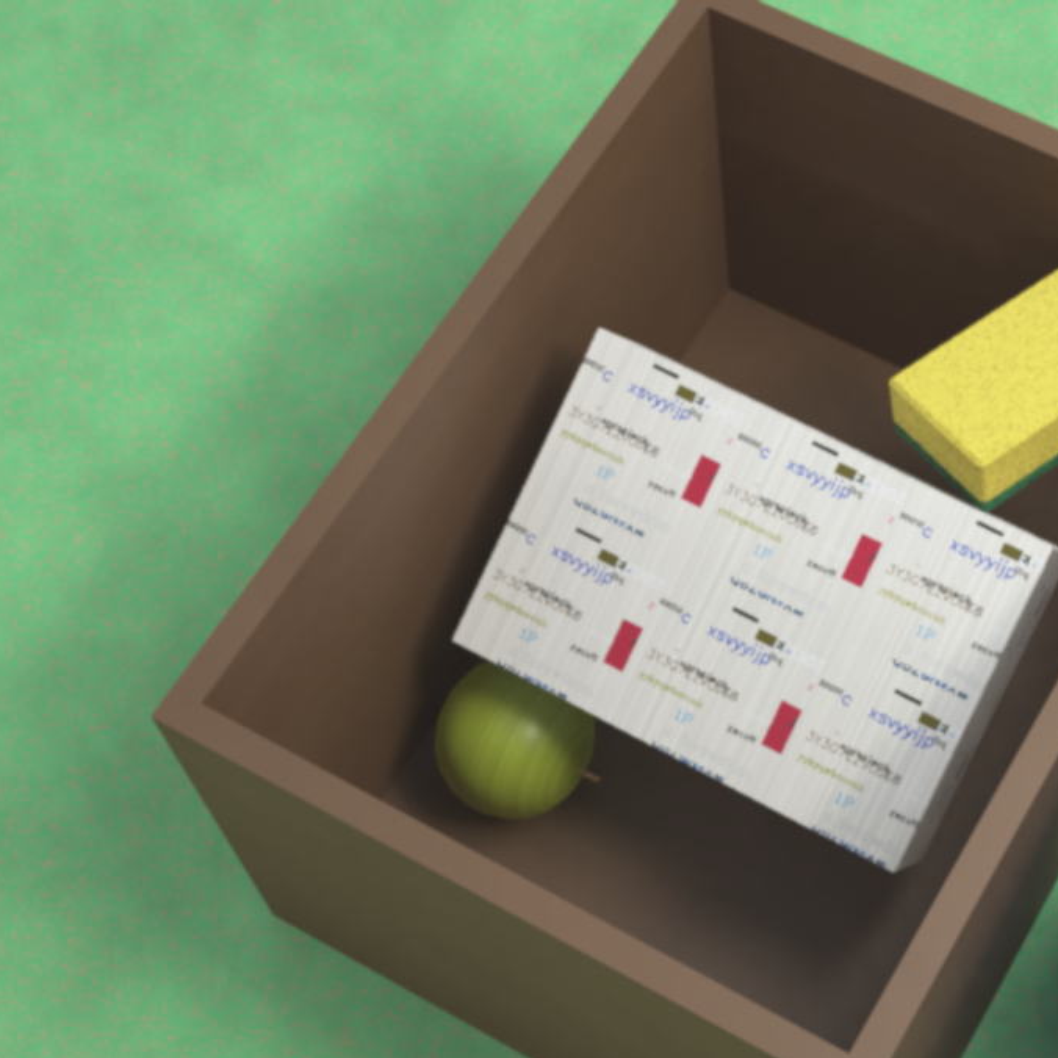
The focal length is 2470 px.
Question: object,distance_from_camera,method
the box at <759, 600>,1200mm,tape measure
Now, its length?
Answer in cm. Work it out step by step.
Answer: Depth = 120.0 cm (as stated)
Edges: (523, 489), (990, 716)
Size in pixels = sqrt((990 - 523)^2 + (716 - 489)^2) = 519 px
True size = depth * size in pixels / focal length = 120.0 * 519 / 2470 = 25.2 cm
